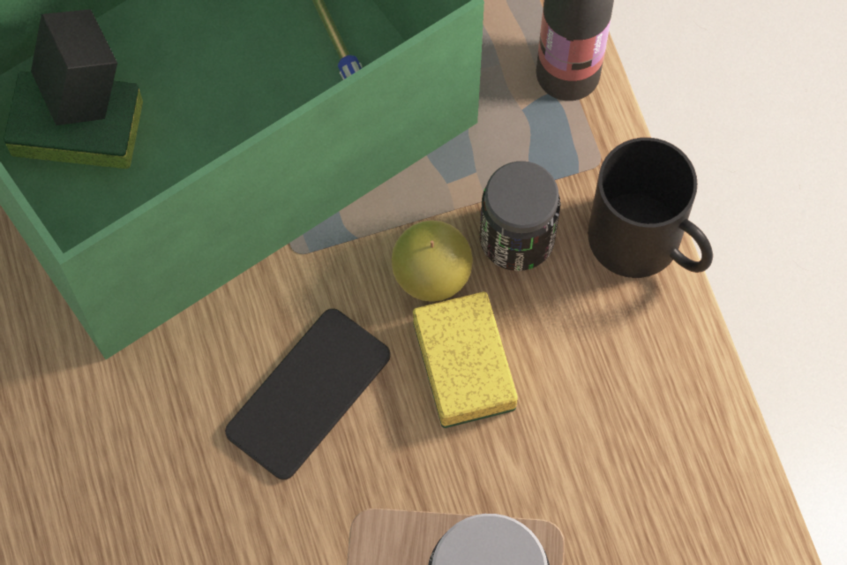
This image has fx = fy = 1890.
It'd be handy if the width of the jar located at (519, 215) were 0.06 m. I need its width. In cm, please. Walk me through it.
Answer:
Depth ≈ 161.8 cm
Edges: (481, 213), (558, 218)
Size in pixels = √((558 − 481)² + (218 − 213)²) = 77 px
True size = depth × size in pixels ÷ focal length = 161.8 × 77 ÷ 1890 = 6.6 cm
